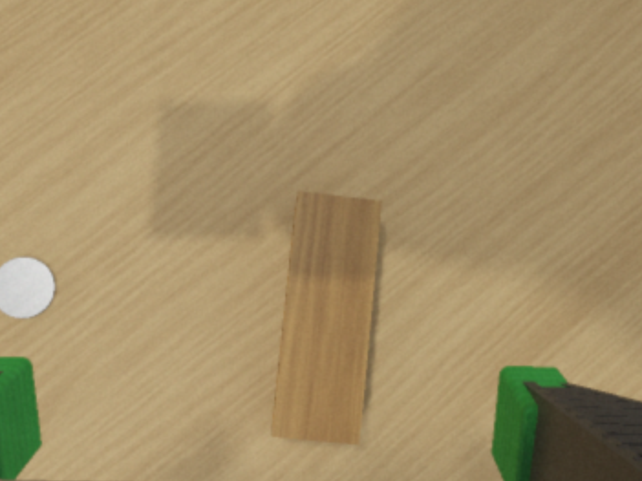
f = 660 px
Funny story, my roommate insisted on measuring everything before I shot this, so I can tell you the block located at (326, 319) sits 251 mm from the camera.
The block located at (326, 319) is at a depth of 251 mm.
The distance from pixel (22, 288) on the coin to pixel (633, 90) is 283 mm.
